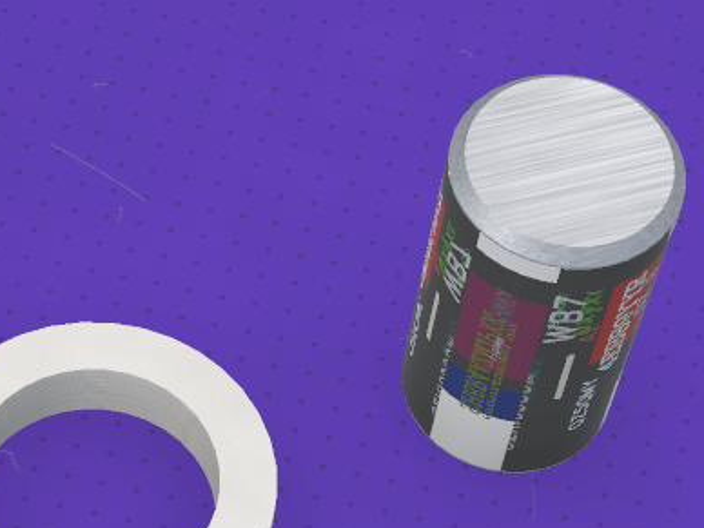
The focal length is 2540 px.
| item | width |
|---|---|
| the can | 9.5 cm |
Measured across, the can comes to 9.5 cm.
